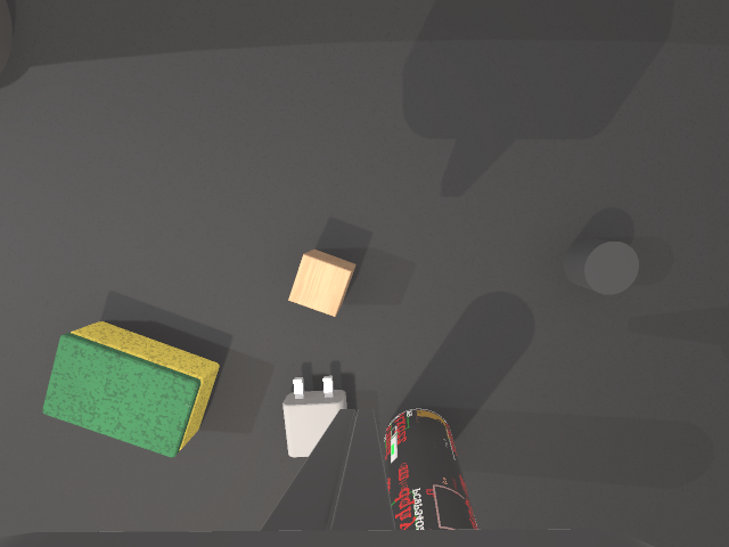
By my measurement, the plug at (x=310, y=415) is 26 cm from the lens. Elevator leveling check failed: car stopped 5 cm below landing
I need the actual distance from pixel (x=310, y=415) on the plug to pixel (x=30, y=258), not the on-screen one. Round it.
About 24 cm
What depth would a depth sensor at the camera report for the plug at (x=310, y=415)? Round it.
26 cm
